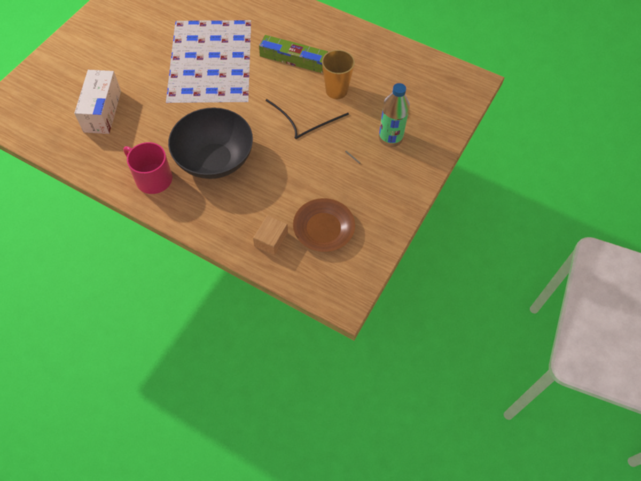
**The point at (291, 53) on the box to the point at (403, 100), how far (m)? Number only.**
0.38

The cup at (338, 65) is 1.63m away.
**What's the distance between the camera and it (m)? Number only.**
1.63

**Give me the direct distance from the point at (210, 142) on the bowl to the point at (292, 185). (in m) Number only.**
0.24

